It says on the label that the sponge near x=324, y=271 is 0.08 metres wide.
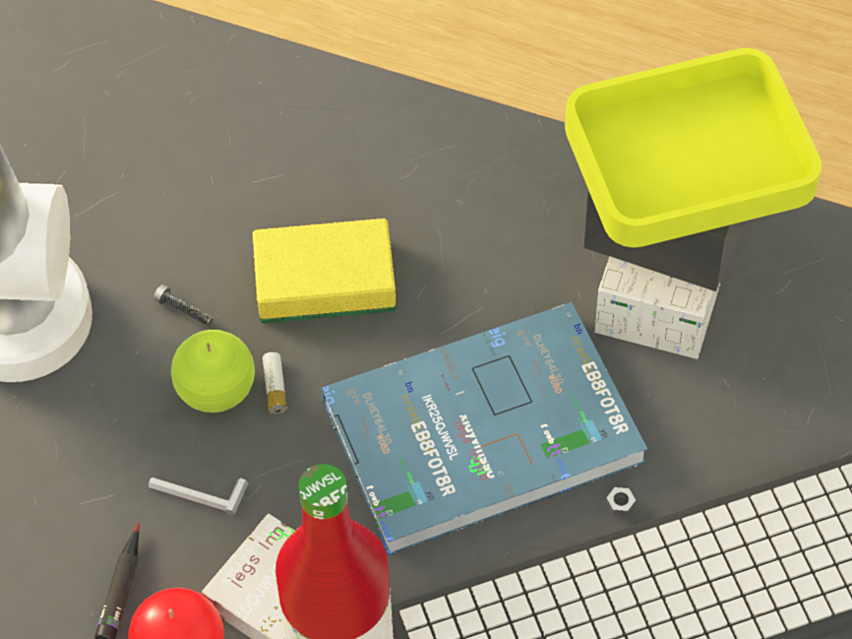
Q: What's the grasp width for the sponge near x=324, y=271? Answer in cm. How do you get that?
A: Actual size ≈ 8.0 cm (your figure)
Answer: 8.0 cm
